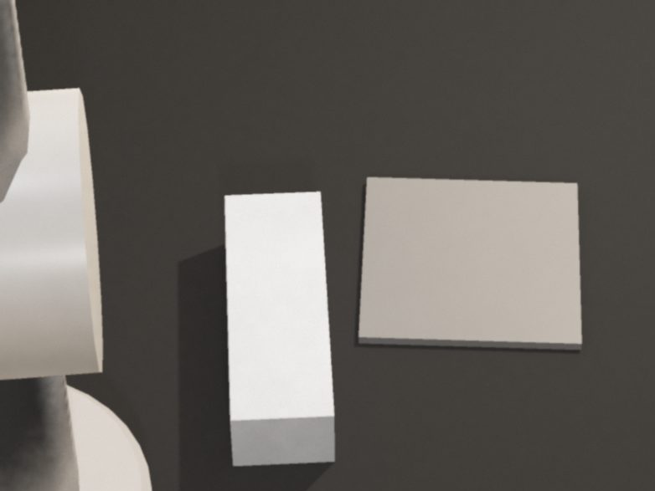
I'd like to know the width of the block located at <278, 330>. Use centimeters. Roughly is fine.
4cm

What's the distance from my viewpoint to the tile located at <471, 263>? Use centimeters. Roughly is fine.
116cm

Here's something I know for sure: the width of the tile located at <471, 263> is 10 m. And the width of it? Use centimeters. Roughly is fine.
I think there's been a mix-up: it looks like 10cm, not 10 m.

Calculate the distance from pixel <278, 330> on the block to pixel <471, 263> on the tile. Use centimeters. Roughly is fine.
12cm

